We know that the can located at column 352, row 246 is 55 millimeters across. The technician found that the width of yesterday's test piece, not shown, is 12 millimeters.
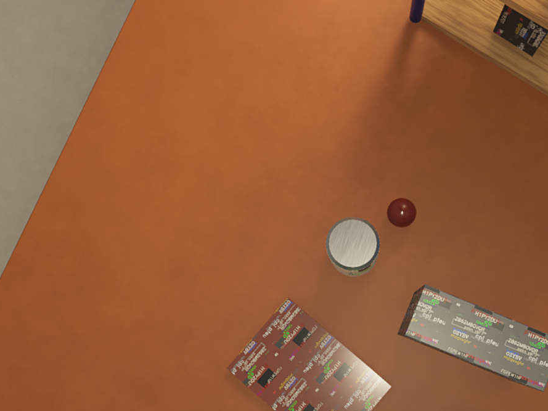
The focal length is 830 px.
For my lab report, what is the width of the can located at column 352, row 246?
55 millimeters

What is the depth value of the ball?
933 millimeters

